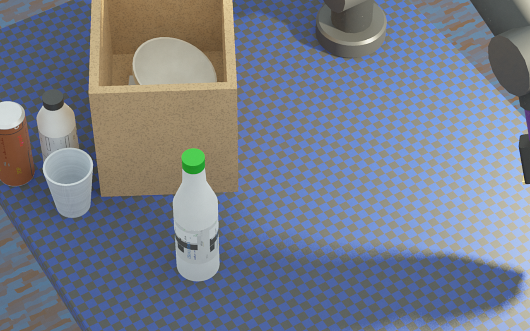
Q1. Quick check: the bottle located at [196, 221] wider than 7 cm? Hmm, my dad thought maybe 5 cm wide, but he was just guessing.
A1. no

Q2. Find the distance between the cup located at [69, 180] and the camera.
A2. 216 cm

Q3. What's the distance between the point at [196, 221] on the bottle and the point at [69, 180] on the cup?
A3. 27 cm

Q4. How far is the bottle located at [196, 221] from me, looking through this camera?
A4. 198 cm

